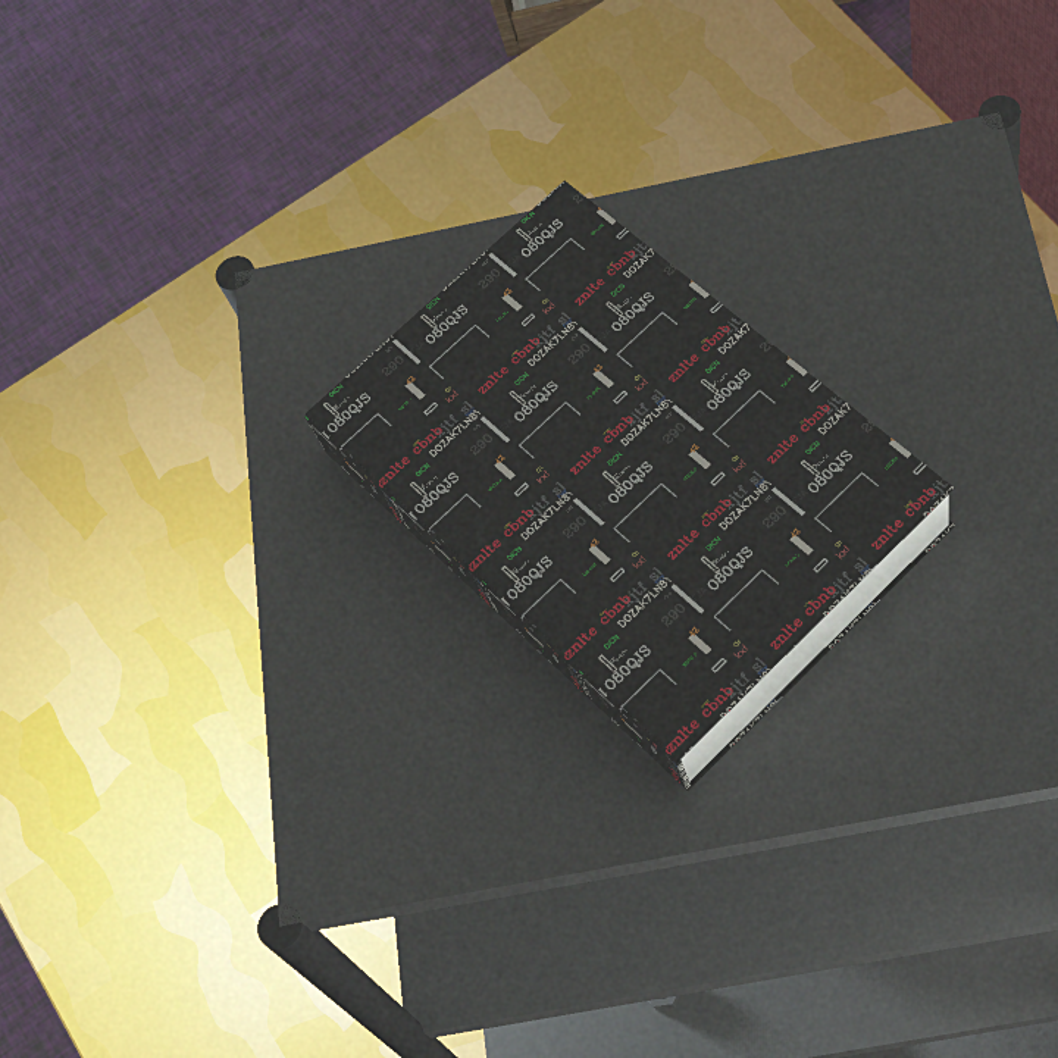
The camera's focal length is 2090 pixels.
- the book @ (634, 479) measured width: 0.15 m
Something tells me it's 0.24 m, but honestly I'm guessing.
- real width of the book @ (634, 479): 0.15 m
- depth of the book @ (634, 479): 0.83 m
